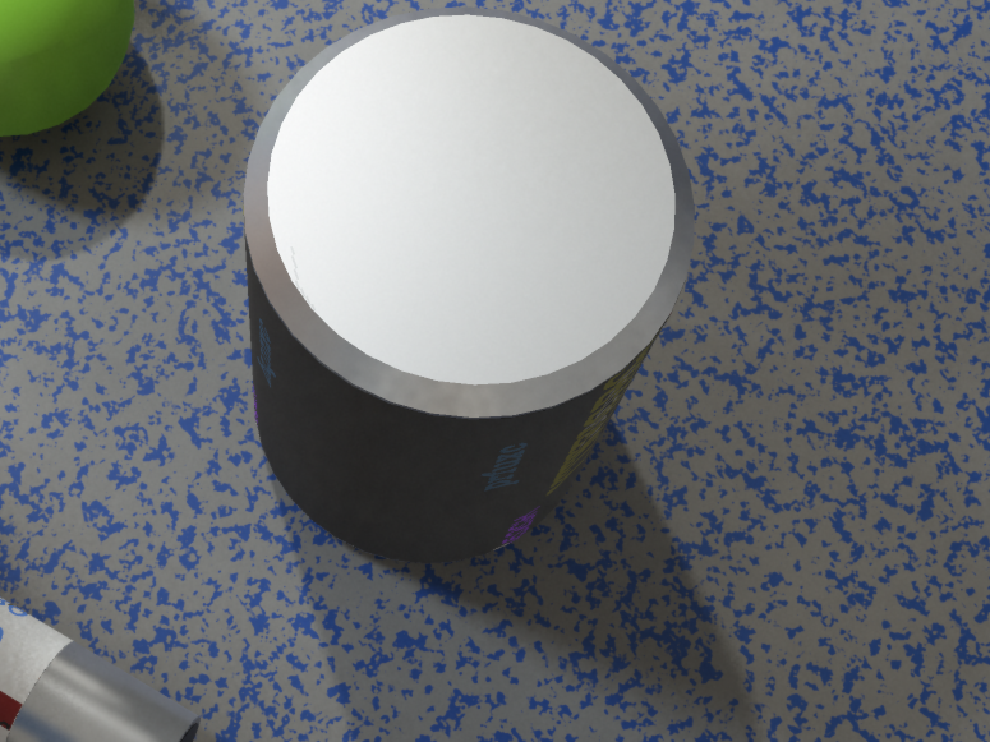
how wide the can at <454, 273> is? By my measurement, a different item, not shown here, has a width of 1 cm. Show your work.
Distance from the camera ≈ 27.7 cm
Edge pixels: (248, 296), (686, 271)
Size in pixels = √((686 − 248)² + (296 − 271)²) = 439 px
Focal length ≈ 1700 px
True size = distance from the camera × size in pixels ÷ focal length = 27.7 × 439 ÷ 1700 = 7.2 cm
